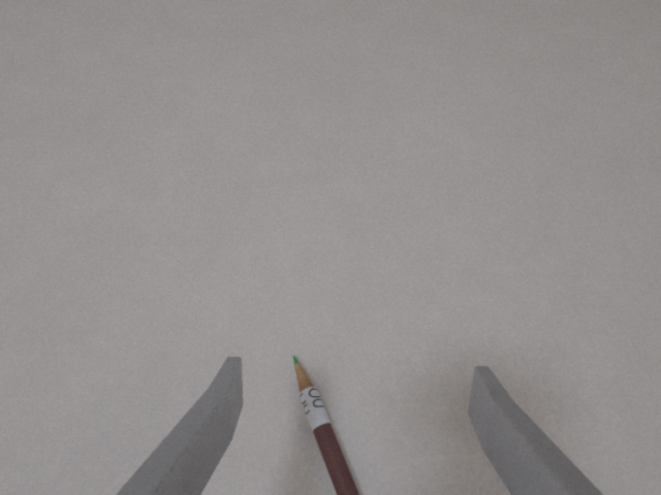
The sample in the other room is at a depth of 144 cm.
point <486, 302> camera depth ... 30 cm
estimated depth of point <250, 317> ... 29 cm
